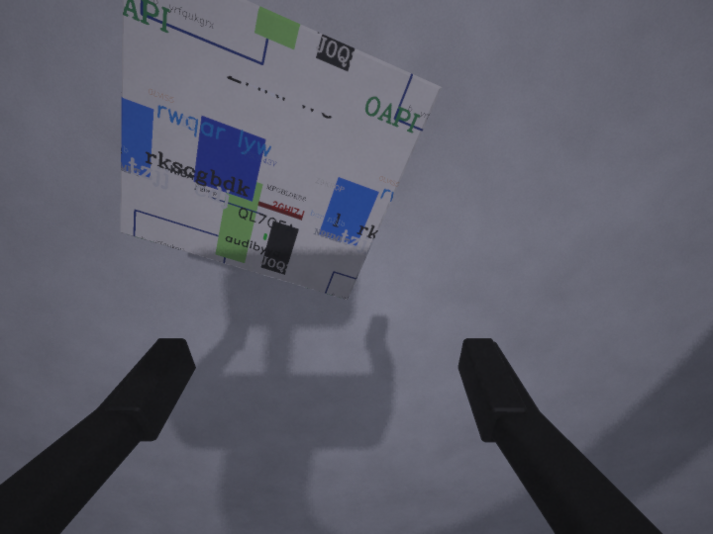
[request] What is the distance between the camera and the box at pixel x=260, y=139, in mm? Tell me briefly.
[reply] Estimated at 98 millimetres.
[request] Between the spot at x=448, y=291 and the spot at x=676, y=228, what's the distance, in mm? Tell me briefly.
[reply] ~135 millimetres
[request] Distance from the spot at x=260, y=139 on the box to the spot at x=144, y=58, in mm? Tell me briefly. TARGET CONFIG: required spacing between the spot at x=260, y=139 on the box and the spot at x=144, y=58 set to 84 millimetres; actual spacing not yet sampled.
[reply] Approximately 35 millimetres.
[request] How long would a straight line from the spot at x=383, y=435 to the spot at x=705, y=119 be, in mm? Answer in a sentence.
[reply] It's about 300 millimetres.
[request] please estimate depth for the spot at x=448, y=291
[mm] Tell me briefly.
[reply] Maybe 217 millimetres.
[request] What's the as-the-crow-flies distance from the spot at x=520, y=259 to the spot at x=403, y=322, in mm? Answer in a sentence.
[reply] The distance is about 85 millimetres.
